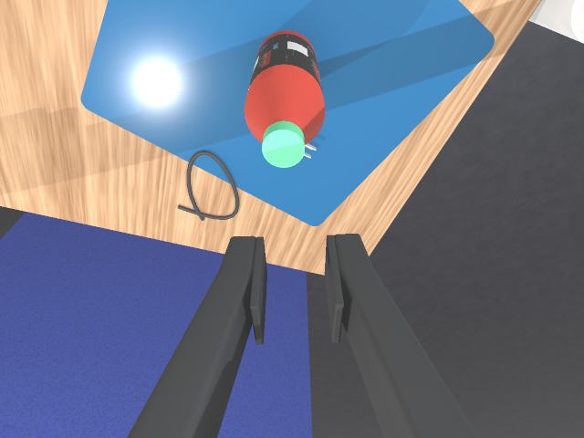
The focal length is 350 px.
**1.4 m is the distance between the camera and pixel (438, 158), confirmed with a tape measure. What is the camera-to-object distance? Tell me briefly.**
Measured from the camera, pixel (438, 158) is 1.4 m away.

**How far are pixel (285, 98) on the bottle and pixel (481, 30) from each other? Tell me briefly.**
A string stretched from pixel (285, 98) on the bottle to pixel (481, 30) would measure 0.262 m.

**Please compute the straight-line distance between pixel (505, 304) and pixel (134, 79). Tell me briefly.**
The 3D distance between pixel (505, 304) and pixel (134, 79) comes to 2.277 m.

